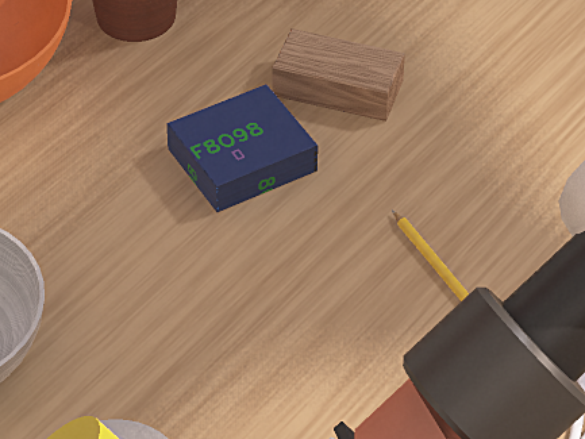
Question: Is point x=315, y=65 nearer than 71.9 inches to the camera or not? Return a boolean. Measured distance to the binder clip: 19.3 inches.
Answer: True

